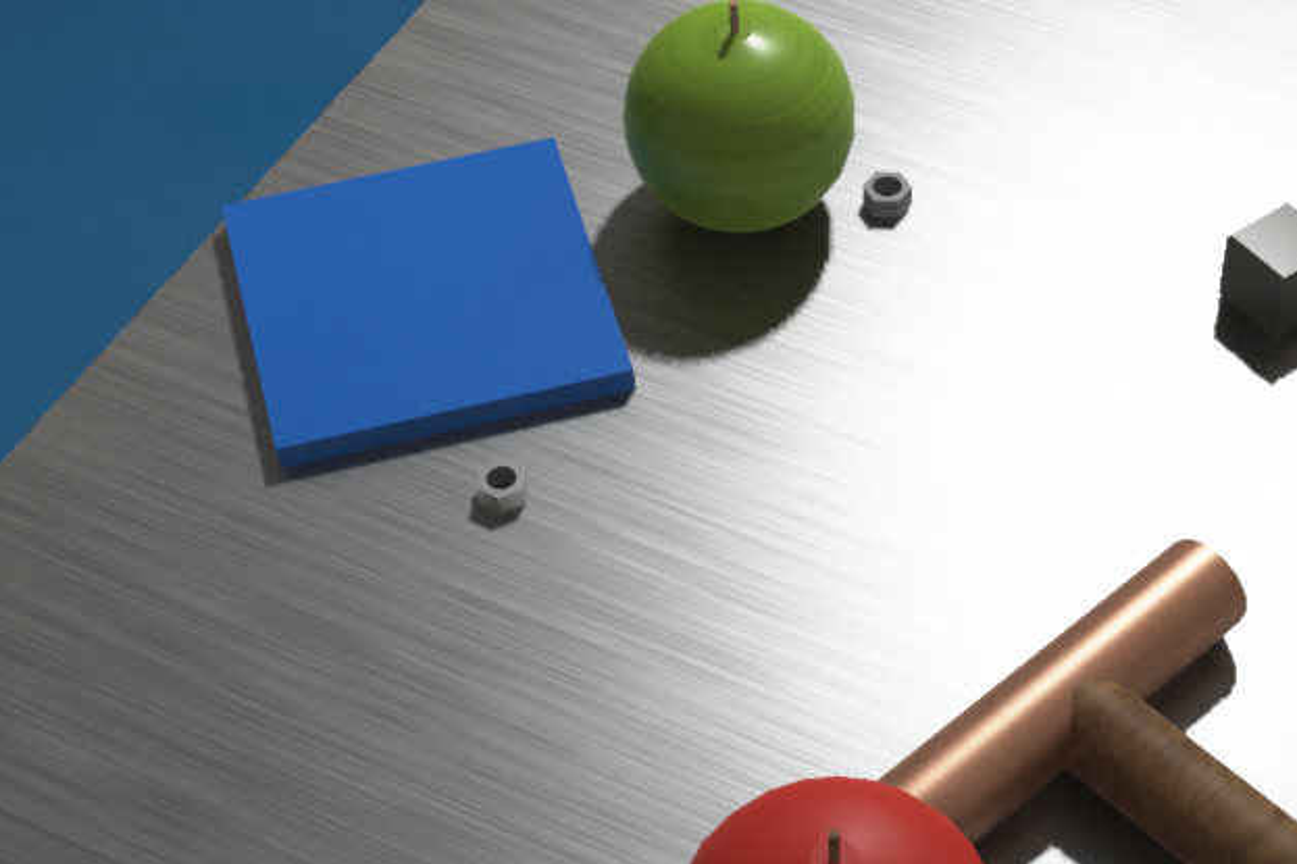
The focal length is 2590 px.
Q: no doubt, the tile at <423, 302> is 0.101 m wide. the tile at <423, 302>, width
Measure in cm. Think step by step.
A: Real size: about 10.1 cm (your figure)
Answer: 10.1 cm
